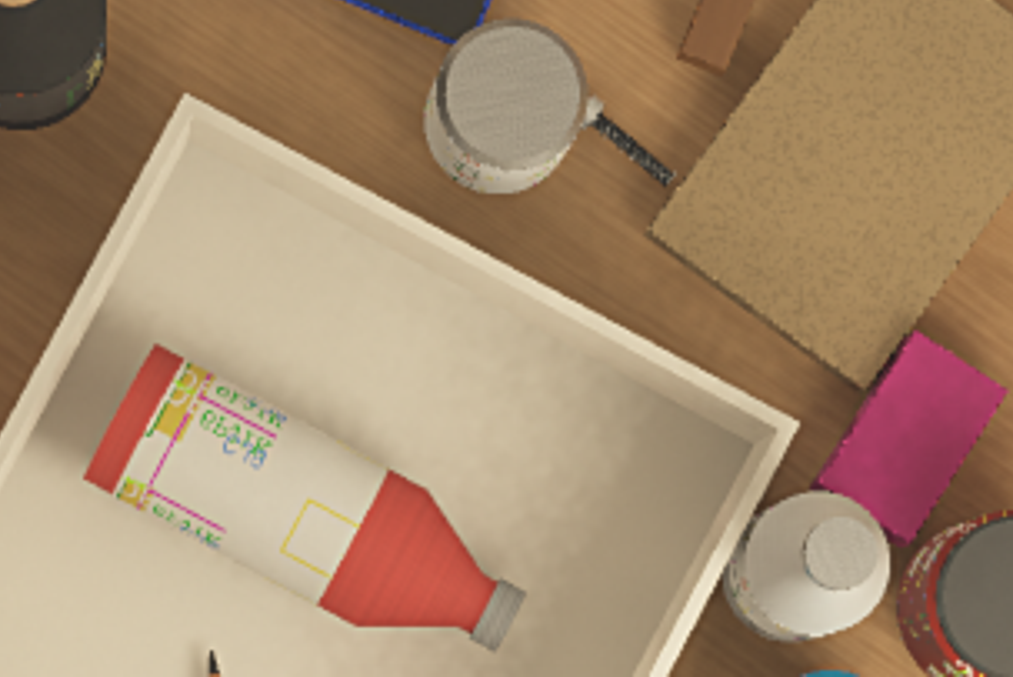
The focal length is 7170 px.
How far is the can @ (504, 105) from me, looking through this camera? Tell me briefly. That's 3.1 m.
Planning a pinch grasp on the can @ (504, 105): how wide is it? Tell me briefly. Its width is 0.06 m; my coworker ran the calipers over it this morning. 0.06 m
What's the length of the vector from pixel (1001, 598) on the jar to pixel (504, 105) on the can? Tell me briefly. I get 0.28 m.
